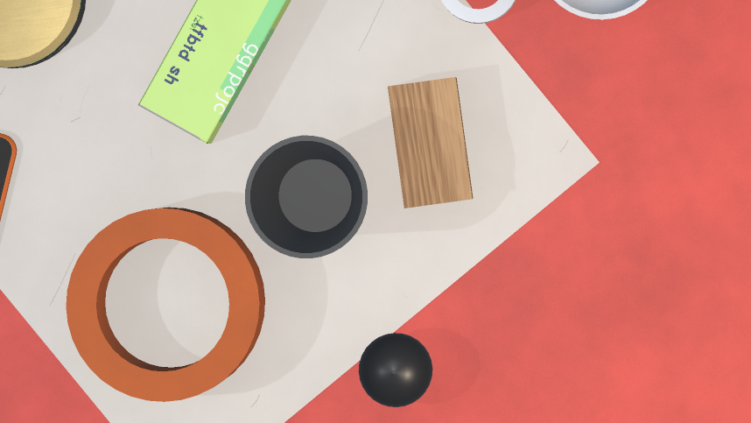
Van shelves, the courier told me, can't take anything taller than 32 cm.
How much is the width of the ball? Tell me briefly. For the ball, the width is 4 cm.
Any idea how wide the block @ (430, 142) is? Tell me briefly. The span of the block @ (430, 142) from edge to edge is 4 cm.
